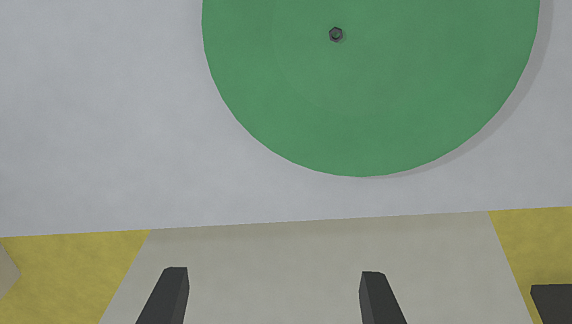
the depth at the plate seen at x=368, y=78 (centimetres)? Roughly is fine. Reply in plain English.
Roughly 35 centimeters from the viewpoint.
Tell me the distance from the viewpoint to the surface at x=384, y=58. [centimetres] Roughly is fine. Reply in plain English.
The depth is 34 centimeters.
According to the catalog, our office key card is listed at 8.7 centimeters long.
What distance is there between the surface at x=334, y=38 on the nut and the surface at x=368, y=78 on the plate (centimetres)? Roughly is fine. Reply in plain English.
They're about 4 centimeters apart.
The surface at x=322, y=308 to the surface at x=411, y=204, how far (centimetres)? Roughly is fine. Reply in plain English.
About 40 centimeters, straight-line.
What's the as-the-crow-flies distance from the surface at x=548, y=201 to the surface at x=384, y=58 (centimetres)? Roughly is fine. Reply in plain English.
Close to 21 centimeters.
